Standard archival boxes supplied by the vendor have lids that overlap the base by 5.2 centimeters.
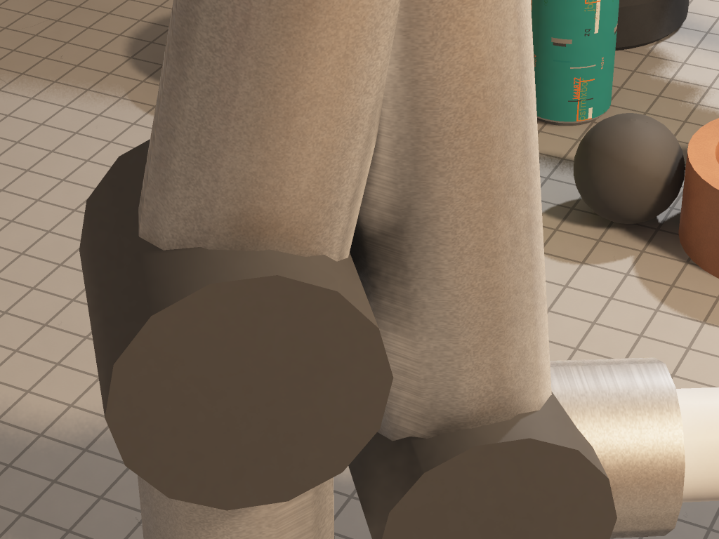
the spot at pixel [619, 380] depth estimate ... 61 centimeters
